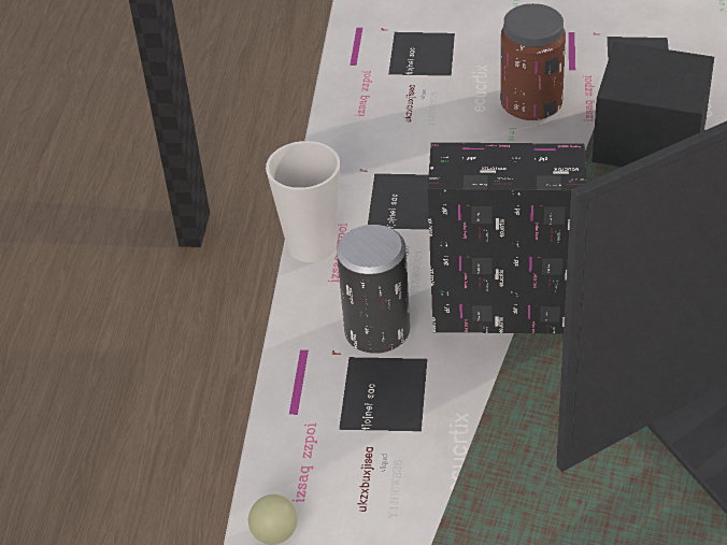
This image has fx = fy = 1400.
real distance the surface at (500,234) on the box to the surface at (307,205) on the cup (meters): 0.22
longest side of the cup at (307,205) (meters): 0.13
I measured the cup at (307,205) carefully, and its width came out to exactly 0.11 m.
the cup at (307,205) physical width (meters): 0.11
